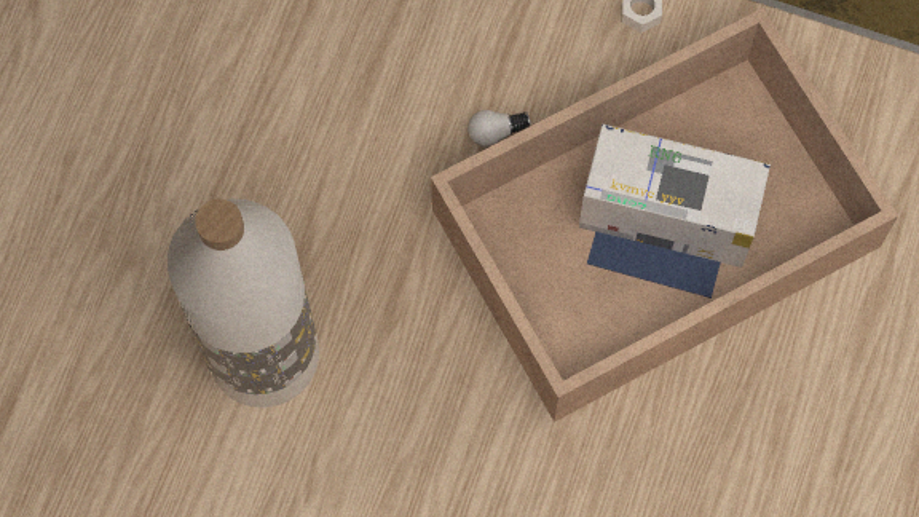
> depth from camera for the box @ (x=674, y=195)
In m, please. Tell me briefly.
Close to 1.6 metres.
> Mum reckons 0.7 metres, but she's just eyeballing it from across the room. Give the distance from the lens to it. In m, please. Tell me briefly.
Roughly 1.6 metres.
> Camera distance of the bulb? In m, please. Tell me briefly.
The depth is 1.7 metres.
